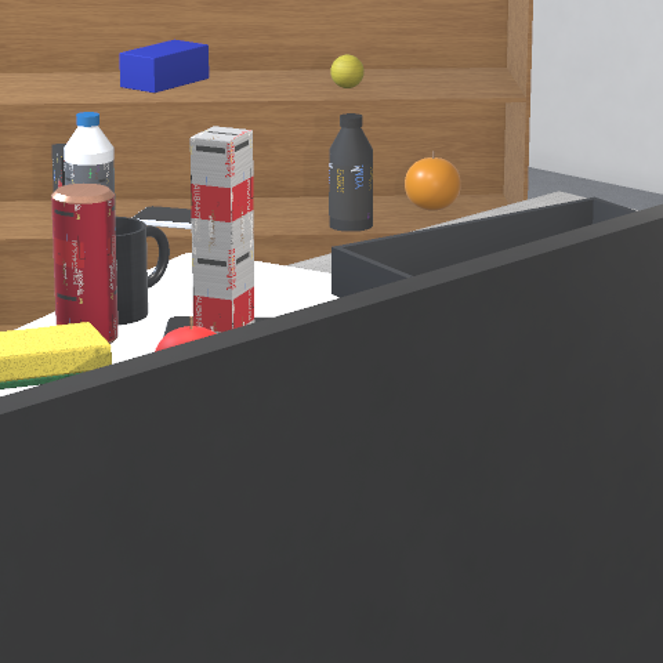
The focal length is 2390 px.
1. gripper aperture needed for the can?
0.05 metres
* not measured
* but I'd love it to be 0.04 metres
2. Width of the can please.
0.05 metres
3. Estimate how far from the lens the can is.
2.01 metres
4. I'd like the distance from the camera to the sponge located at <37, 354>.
1.94 metres
